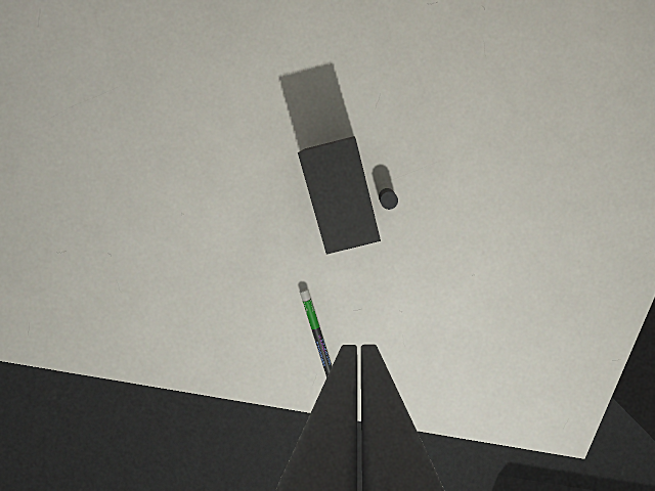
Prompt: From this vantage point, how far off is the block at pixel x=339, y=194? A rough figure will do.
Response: Around 15 in

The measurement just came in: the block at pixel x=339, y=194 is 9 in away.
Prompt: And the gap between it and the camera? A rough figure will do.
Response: 9 in

